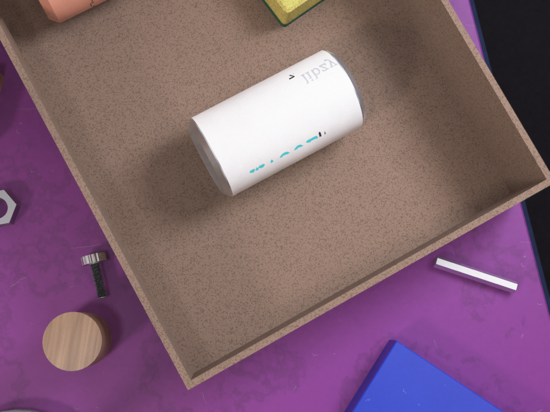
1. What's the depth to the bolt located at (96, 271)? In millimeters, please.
626
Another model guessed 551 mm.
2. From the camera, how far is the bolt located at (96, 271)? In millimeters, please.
626
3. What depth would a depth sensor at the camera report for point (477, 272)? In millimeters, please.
652
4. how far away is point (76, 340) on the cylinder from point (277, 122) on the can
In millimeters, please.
209
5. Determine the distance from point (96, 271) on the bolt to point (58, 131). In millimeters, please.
111
